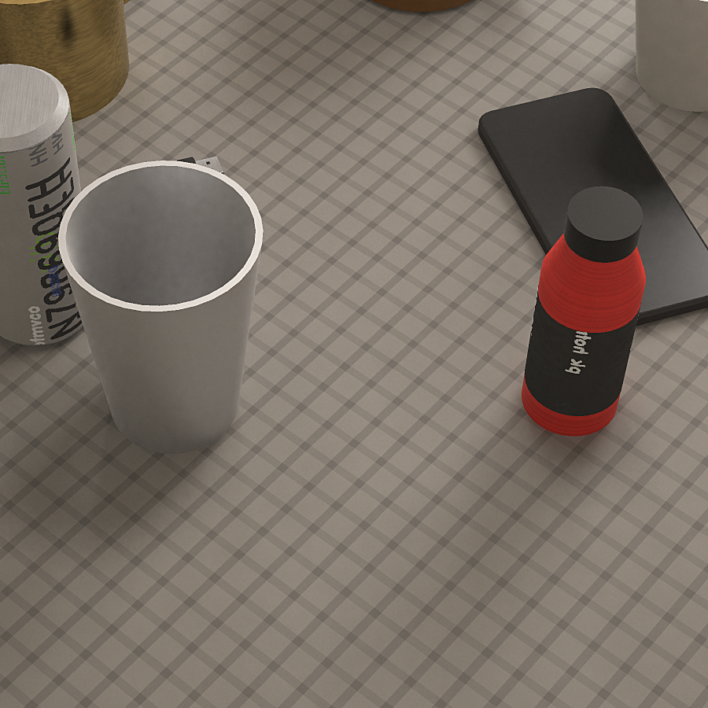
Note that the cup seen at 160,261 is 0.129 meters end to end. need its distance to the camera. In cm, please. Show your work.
Actual size = 12.9 cm (as stated)
Opposite edges: (137, 164), (224, 434)
Size in pixels = √((224 - 137)² + (434 - 164)²) = 284 px
Focal length ≈ 1820 px
Distance from the camera = focal length · actual size / size in pixels = 1820 · 12.9 / 284 = 82.7 cm
